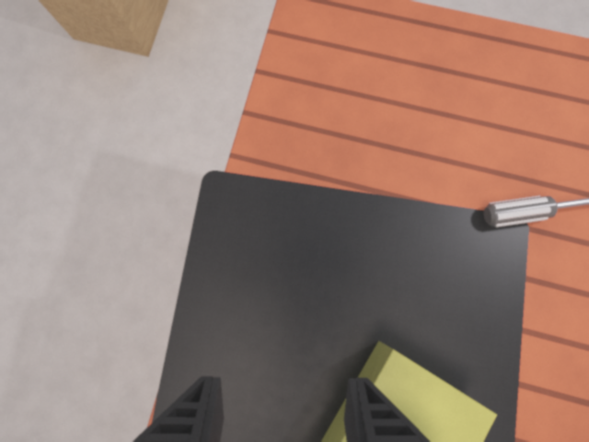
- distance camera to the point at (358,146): 46.6 cm
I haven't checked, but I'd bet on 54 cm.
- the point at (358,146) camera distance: 46.6 cm
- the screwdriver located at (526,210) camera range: 42.4 cm
